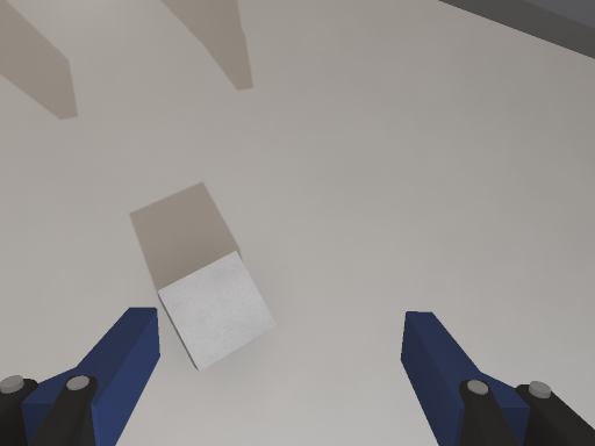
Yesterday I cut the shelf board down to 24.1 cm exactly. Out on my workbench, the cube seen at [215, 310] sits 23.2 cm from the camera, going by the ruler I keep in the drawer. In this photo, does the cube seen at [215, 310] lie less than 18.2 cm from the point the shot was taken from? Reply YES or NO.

NO

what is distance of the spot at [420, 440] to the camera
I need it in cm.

29.4 cm

